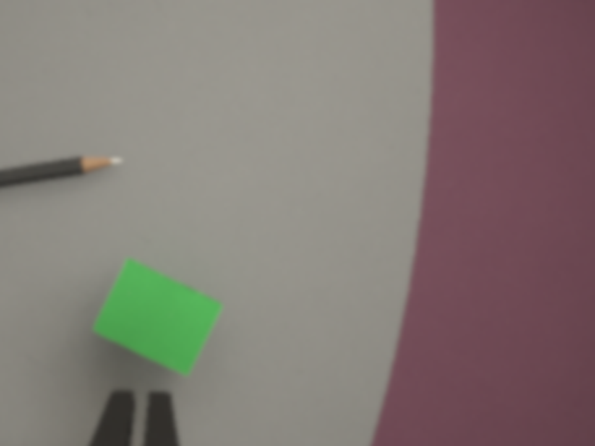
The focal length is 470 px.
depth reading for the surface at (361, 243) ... 0.27 m.
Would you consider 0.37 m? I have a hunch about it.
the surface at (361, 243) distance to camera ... 0.27 m.
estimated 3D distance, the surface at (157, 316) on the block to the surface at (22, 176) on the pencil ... 0.101 m.
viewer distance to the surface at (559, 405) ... 1.266 m.
